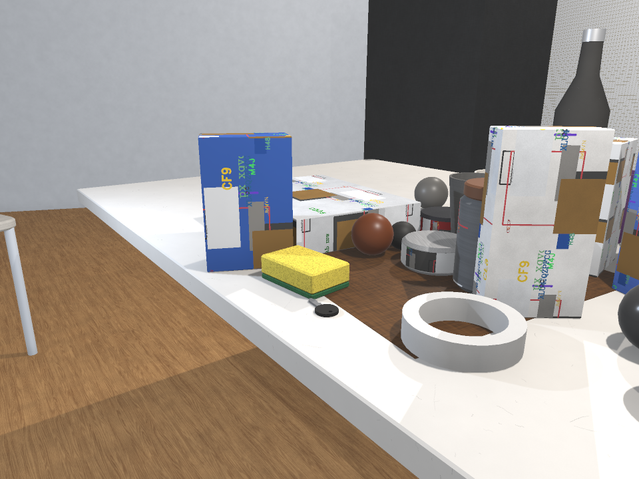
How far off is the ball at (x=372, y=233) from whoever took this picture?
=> I'd estimate 61.8 cm.
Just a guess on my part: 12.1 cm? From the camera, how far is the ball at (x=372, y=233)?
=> The camera is 61.8 cm from the ball at (x=372, y=233).
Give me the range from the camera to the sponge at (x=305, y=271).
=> I'd estimate 50.8 cm.
